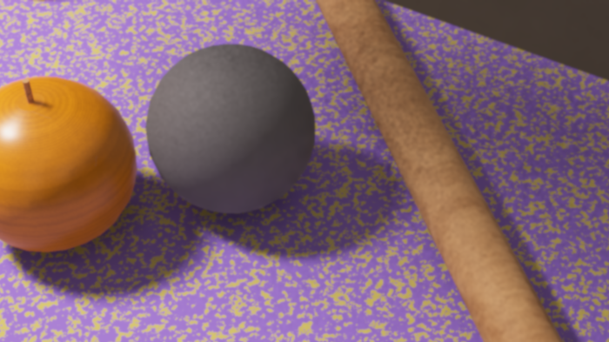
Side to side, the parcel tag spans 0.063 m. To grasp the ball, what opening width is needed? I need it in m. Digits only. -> 0.065
